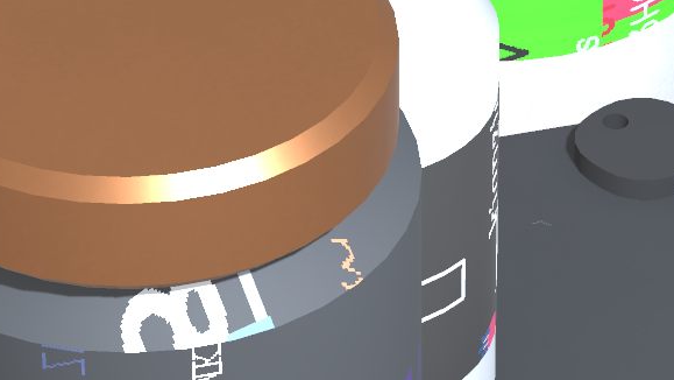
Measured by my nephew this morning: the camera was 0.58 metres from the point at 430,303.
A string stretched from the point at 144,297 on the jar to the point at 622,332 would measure 0.172 metres.
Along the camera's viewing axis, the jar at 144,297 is 0.454 metres out.
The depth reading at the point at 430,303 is 0.58 metres.
